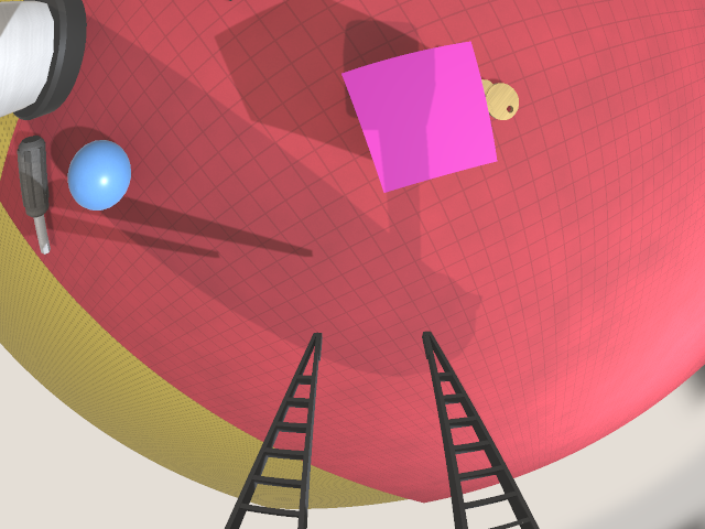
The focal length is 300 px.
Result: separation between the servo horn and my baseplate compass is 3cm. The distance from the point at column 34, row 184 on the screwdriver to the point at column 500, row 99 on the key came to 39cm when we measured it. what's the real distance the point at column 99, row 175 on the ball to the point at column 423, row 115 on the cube 19.9cm.
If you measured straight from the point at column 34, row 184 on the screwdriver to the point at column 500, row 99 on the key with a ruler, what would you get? 39cm.
